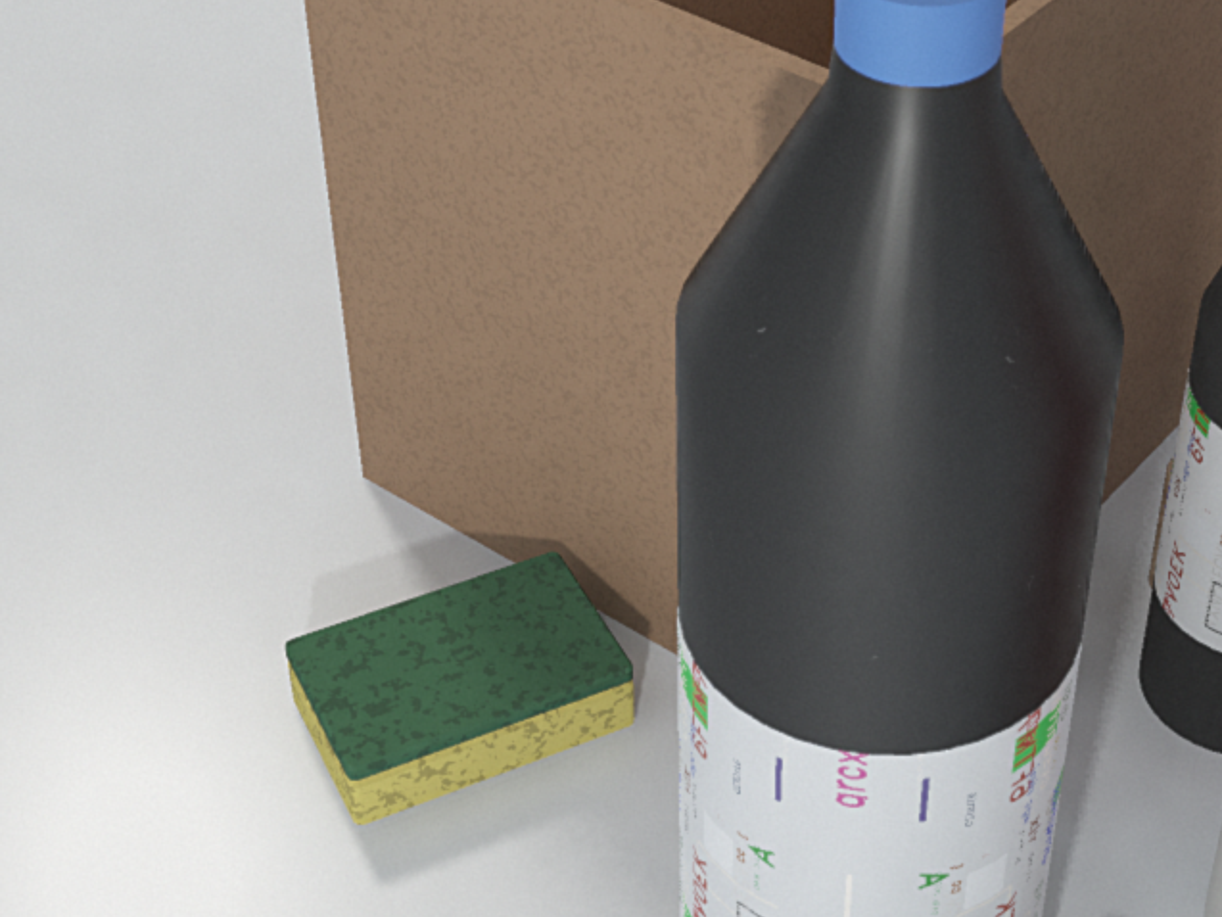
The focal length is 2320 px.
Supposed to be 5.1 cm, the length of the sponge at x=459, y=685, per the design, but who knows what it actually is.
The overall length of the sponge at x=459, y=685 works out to 8.9 cm.
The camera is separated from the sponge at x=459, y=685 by 65.9 cm.
